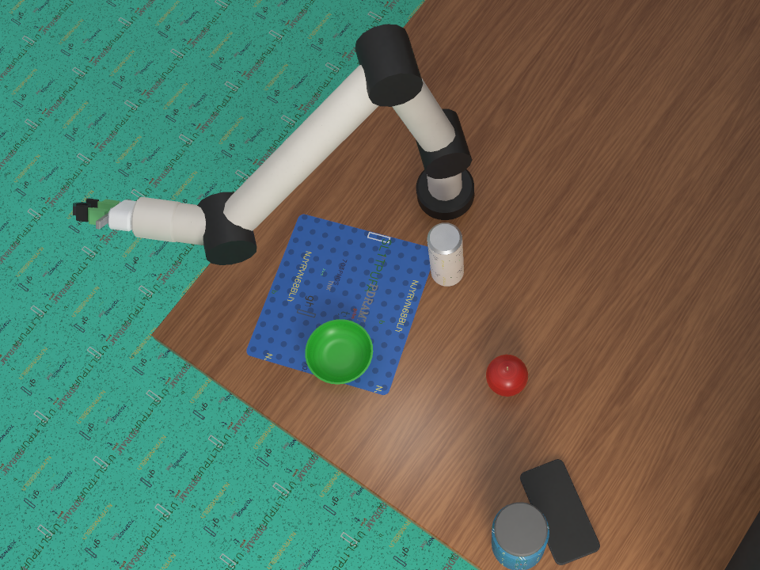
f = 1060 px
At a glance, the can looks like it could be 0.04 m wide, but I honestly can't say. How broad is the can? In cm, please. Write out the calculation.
Depth ≈ 160.4 cm
Edges: (429, 255), (463, 253)
Size in pixels = sqrt((463 - 429)^2 + (255 - 253)^2) = 34 px
Physical size = depth * size in pixels / focal length = 160.4 * 34 / 1060 = 5.1 cm
